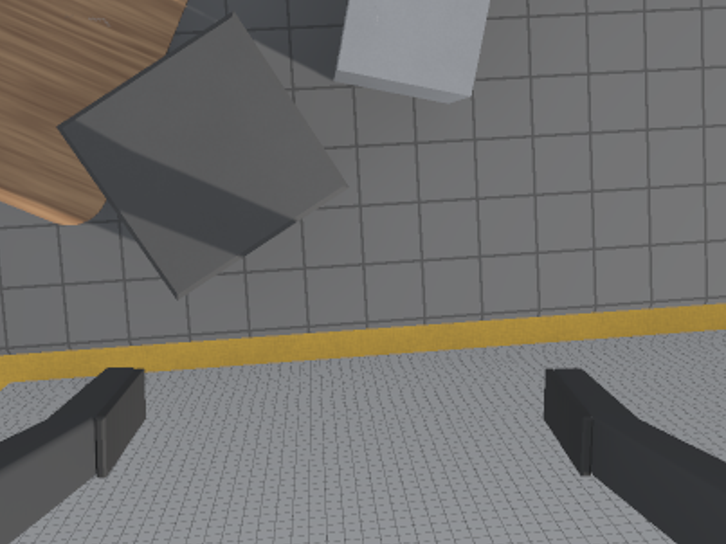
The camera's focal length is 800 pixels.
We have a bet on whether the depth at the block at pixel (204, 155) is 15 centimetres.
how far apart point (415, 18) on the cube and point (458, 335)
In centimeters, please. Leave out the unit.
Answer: 103
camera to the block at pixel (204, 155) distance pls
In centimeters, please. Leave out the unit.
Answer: 20
